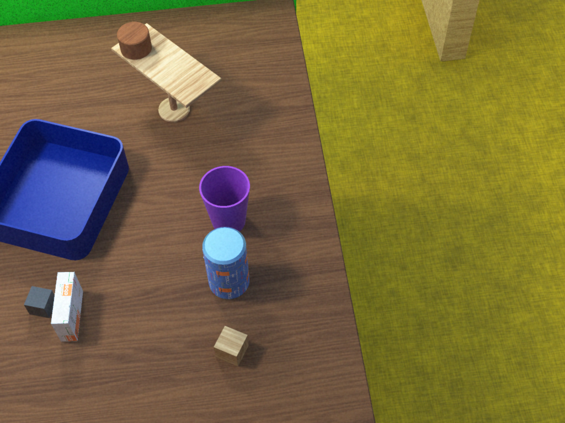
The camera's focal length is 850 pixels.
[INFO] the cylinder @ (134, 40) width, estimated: 0.05 m
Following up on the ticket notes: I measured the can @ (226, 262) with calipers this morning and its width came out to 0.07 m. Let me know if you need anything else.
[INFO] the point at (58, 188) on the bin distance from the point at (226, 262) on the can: 0.43 m
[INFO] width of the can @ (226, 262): 0.07 m
